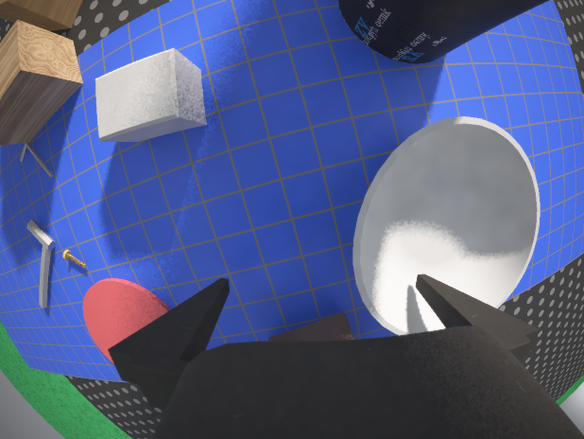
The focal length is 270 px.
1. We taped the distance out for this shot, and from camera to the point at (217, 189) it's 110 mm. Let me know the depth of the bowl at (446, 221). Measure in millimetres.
109
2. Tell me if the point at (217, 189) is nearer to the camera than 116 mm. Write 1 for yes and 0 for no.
1
